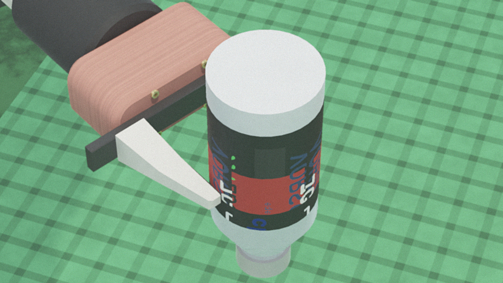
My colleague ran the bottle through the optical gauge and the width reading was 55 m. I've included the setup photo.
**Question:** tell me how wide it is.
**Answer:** 55 m can't be right. It looks like about 55 millimeters.

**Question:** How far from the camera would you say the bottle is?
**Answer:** approximately 624 millimeters

